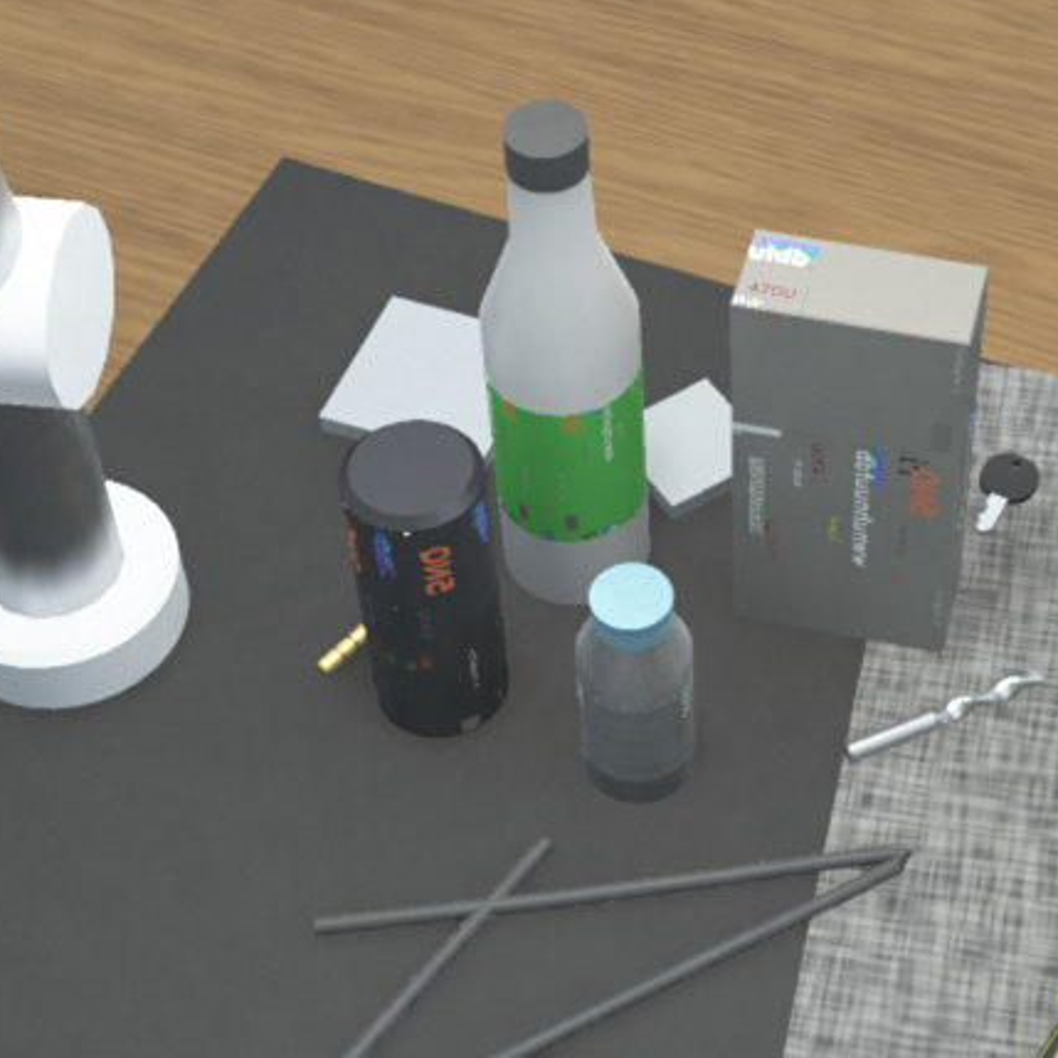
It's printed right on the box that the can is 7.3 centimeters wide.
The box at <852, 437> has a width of 12.3 centimeters.
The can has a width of 7.3 centimeters.
